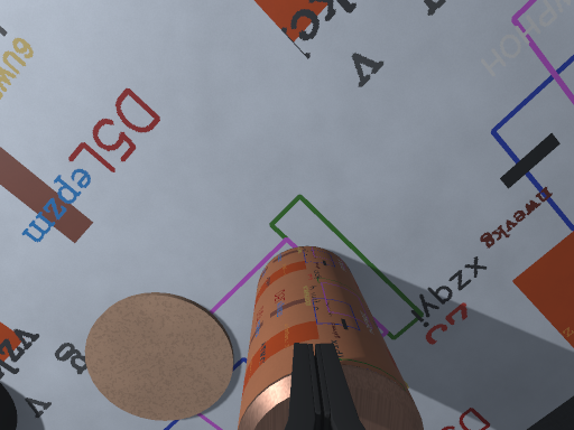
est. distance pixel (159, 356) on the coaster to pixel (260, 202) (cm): 13.2
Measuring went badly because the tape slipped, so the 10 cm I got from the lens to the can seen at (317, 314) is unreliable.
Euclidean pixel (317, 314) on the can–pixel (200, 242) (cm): 11
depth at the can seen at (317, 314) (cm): 14.1
